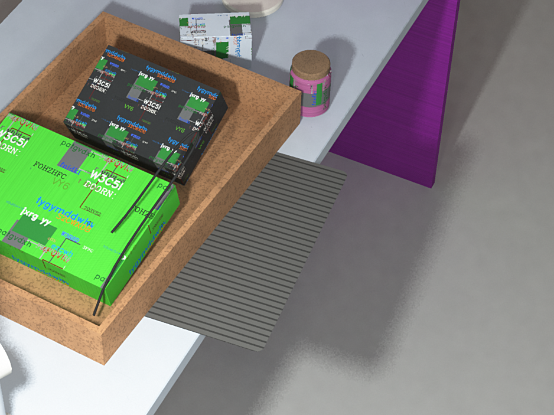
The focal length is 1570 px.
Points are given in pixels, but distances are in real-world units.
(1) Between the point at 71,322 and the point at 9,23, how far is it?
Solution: 77 centimetres or so.
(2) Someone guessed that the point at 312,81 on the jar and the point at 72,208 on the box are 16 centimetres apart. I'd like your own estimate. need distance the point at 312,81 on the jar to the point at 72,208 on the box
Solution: They're about 48 centimetres apart.
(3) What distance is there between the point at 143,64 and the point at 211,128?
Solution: Straight line: 16 centimetres.
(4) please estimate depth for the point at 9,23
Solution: It's roughly 285 centimetres from the lens.
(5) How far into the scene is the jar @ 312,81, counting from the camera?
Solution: 264 centimetres or so.
